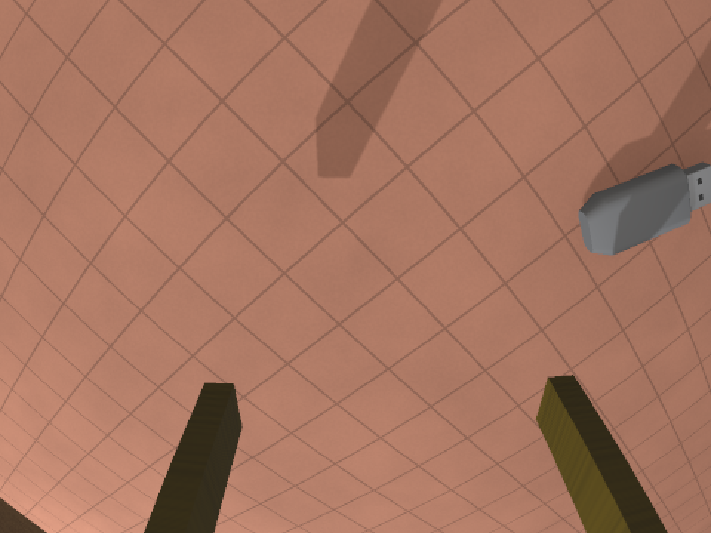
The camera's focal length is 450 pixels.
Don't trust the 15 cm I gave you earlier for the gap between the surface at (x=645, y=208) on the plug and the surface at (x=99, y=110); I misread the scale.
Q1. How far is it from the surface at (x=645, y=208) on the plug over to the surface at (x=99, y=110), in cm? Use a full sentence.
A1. A straight line from the surface at (x=645, y=208) on the plug to the surface at (x=99, y=110) would be 15.3 cm long.

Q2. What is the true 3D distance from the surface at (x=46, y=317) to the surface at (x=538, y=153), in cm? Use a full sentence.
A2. Between the surface at (x=46, y=317) and the surface at (x=538, y=153), the distance is 16.9 cm.

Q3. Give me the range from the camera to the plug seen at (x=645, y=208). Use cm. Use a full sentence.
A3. Measured from the camera, the plug seen at (x=645, y=208) is 10.6 cm away.

